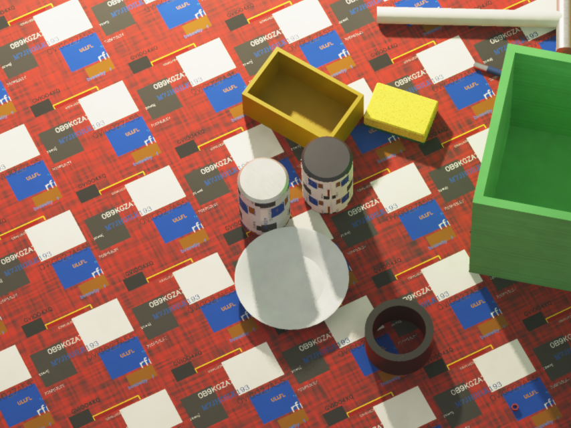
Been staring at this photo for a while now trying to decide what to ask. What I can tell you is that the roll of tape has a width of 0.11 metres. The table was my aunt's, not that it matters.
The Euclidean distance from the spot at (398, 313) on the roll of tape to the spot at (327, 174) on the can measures 0.25 metres.
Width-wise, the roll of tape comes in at 0.11 metres.
